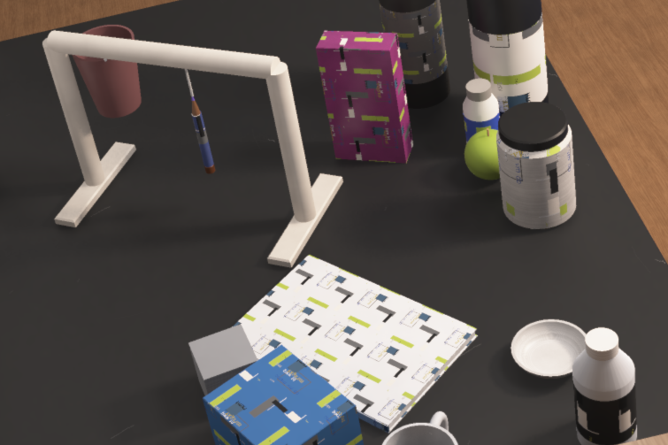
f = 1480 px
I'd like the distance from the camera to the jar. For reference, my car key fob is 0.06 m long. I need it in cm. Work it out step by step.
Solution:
True size ~ 14.6 cm
Edge pixels: (531, 101), (540, 229)
Apparent size = sqrt((540 - 531)**2 + (229 - 101)**2) = 128 px
Distance = focal length * true size / apparent size = 1480 * 14.6 / 128 = 168.8 cm
